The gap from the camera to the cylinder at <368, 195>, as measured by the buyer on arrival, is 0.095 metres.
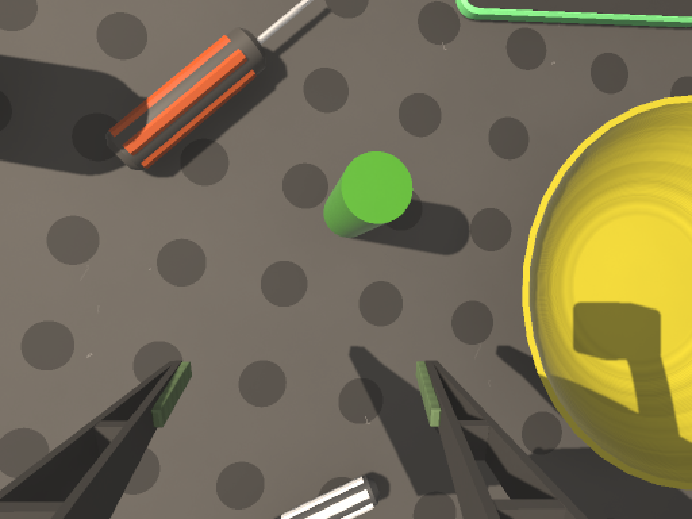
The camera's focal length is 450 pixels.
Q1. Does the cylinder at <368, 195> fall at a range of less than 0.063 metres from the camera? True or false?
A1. false

